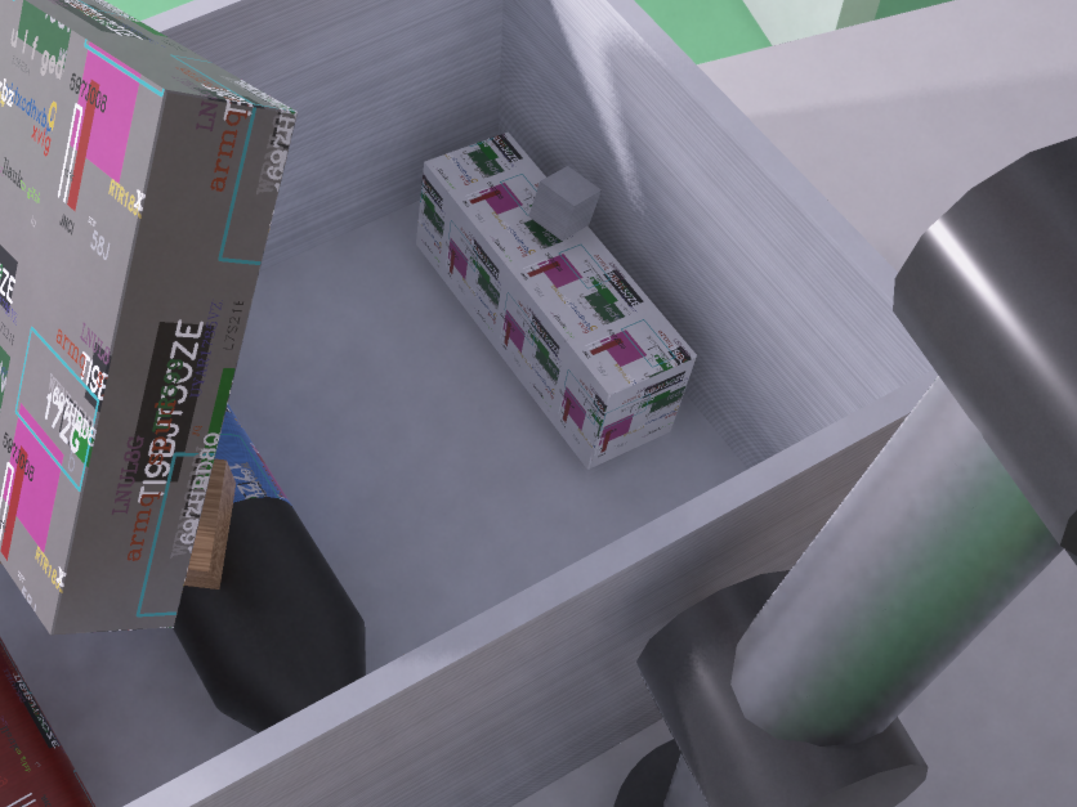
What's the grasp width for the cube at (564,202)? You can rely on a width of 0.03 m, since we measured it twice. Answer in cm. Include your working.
Actual span ≈ 3.0 cm (from the question)
So the width is 3.0 cm.
